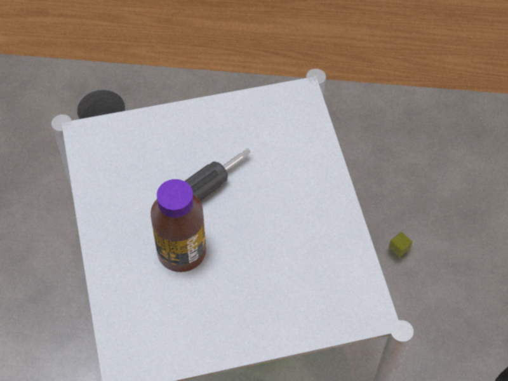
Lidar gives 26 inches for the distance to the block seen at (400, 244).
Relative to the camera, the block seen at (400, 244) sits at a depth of 26 inches.
